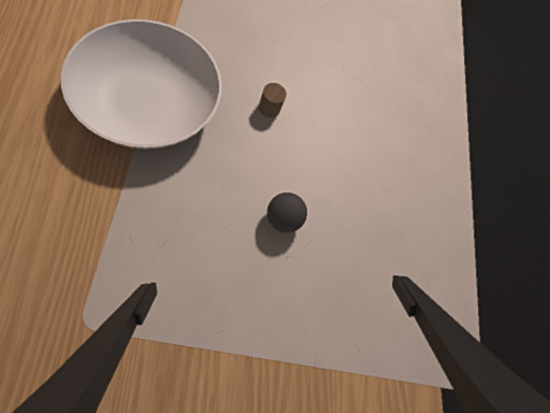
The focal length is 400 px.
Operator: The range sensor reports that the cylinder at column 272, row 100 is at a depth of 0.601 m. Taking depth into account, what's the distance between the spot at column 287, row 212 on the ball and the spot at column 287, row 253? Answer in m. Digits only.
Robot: 0.068
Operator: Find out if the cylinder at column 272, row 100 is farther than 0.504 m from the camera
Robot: Yes.
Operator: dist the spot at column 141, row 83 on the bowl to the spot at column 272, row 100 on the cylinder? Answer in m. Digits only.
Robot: 0.197
